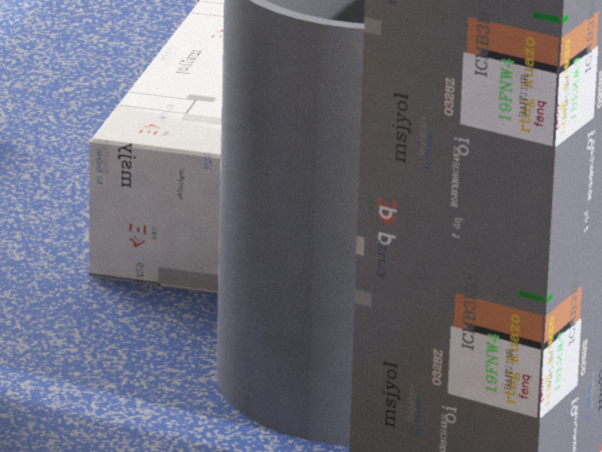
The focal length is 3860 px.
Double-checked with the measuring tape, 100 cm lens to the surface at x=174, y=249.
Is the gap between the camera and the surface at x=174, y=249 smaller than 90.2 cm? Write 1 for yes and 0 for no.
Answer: 0
